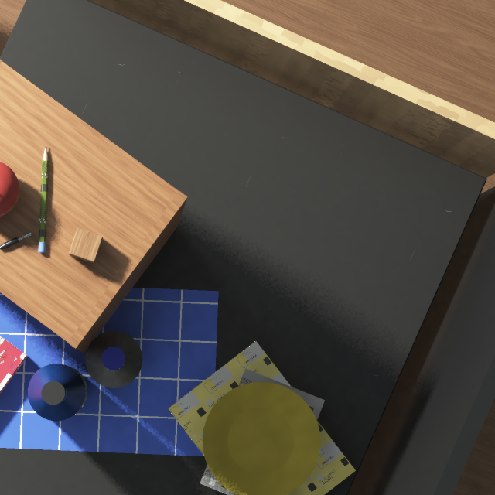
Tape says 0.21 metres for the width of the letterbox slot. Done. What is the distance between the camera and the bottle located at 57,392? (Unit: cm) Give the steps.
Actual span ≈ 7.8 cm
Endpoints: (28, 392), (87, 392)
Apparent span = 87 - 28 = 59 px
Focal length ≈ 1950 px
Depth = focal length · actual span / apparent span = 1950 · 7.8 / 59 = 257.8 cm
